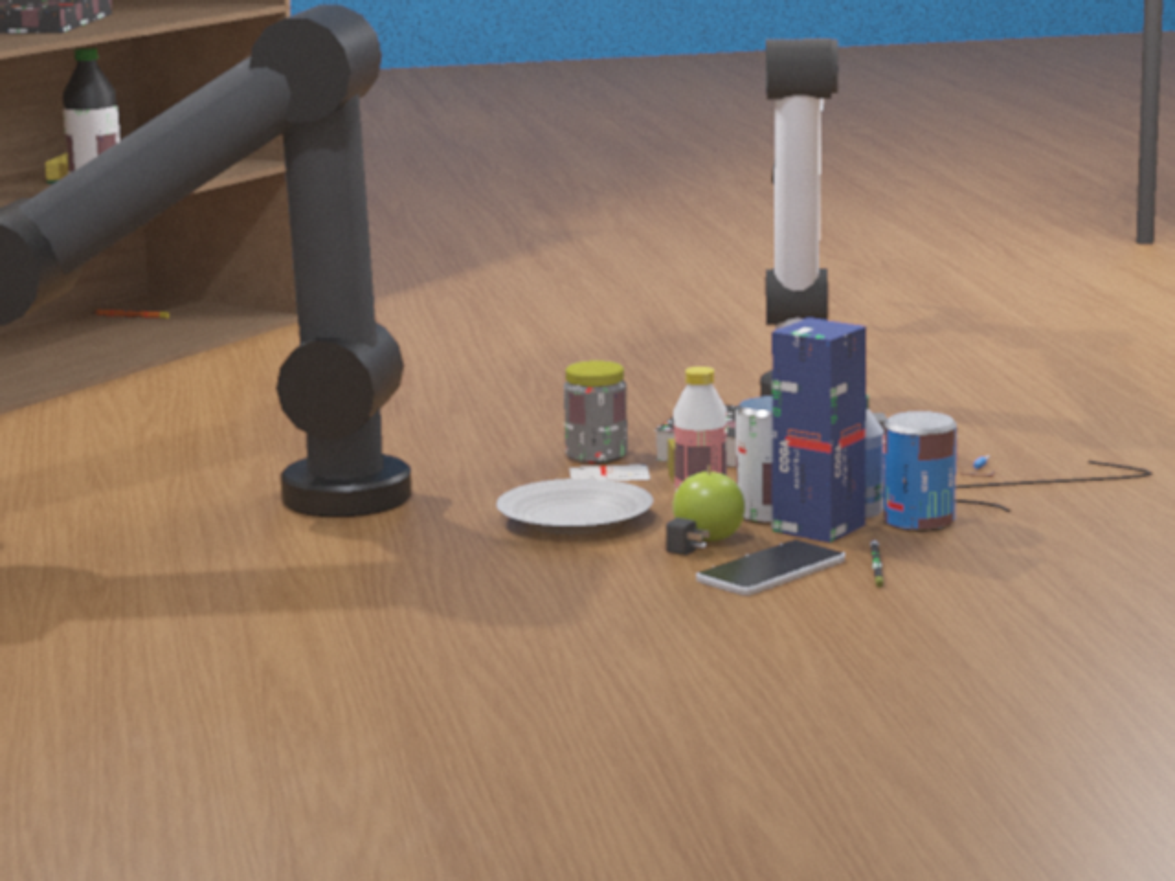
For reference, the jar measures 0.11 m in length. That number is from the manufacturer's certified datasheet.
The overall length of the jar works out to 0.11 m.
